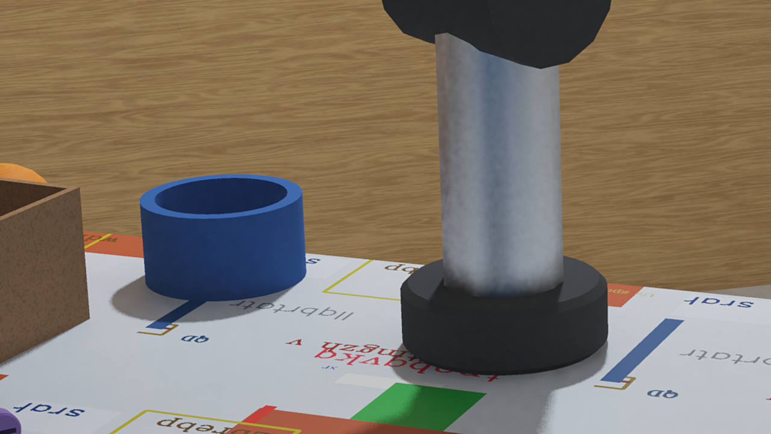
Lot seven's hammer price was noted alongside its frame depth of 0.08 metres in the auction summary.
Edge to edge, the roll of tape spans 0.09 metres.
